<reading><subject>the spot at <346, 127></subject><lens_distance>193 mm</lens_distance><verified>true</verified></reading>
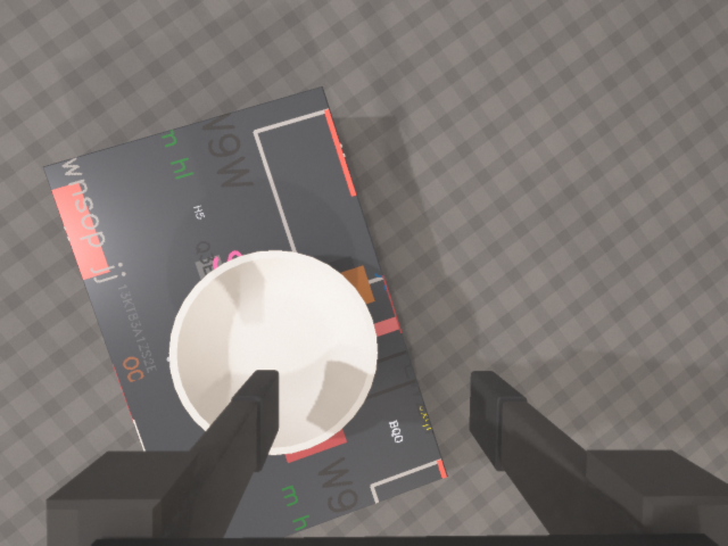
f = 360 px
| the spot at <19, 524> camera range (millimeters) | 184 |
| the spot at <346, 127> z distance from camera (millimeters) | 193 |
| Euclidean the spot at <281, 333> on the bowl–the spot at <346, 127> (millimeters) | 113 |
